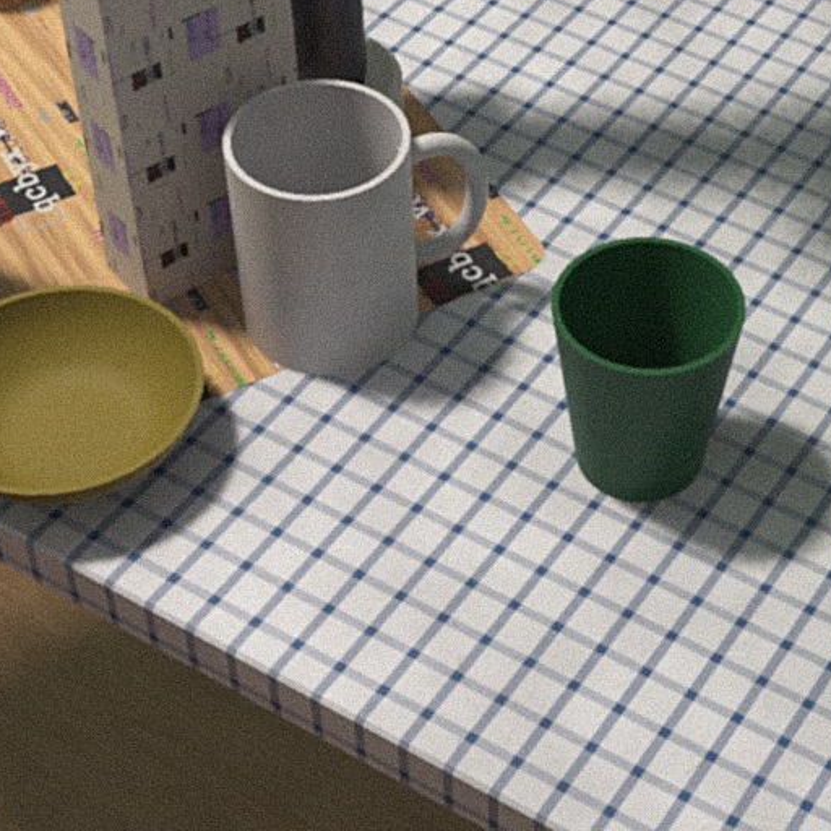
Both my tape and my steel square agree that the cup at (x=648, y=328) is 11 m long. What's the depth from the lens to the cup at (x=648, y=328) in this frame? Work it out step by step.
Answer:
11 m can't be right, so I'll go by the picture.
Actual size ≈ 11.0 cm
Edge pixels: (637, 238), (679, 492)
Apparent size = √((679 - 637)² + (492 - 238)²) = 257 px
Focal length ≈ 2170 px
Depth = focal length · actual size / apparent size = 2170 · 11.0 / 257 = 92.9 cm
